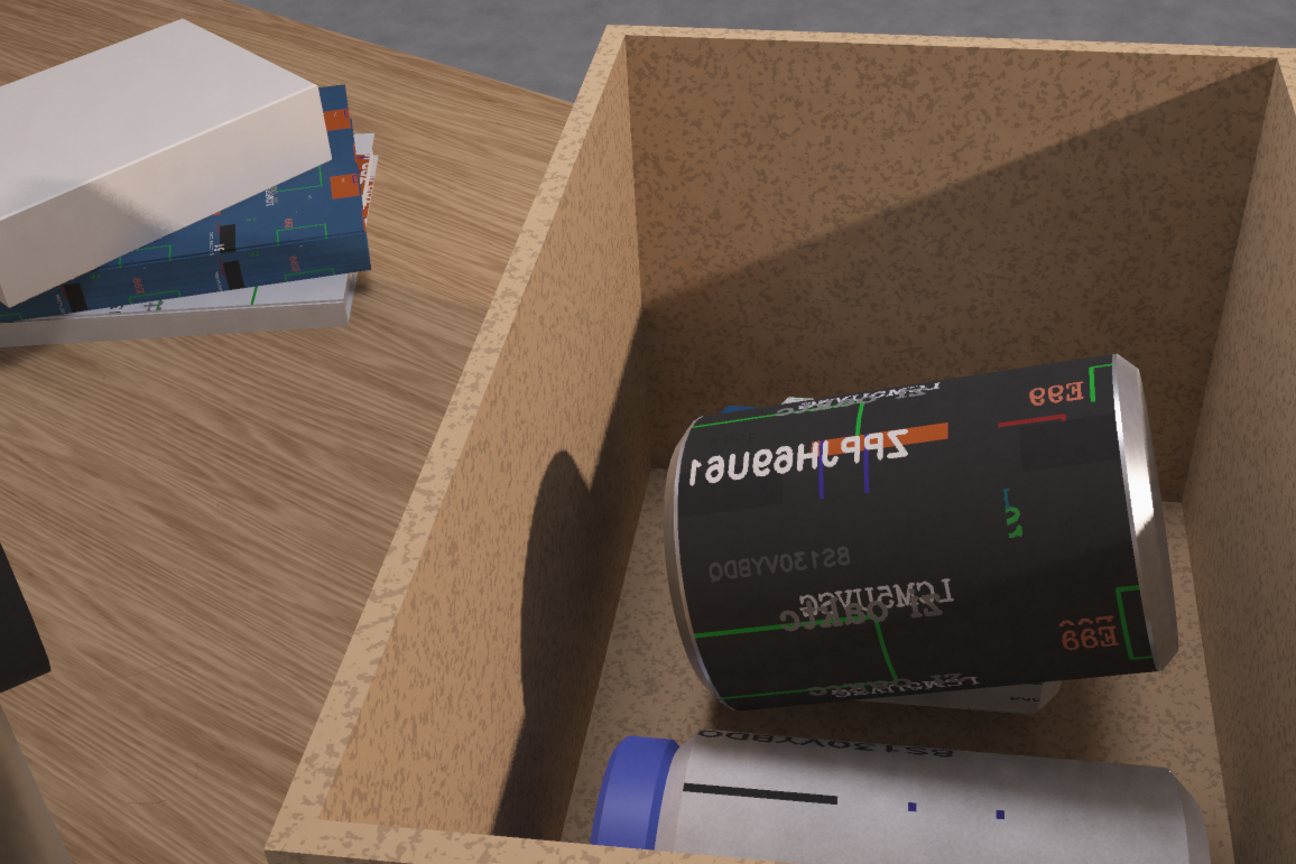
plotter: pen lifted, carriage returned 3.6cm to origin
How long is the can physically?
11cm
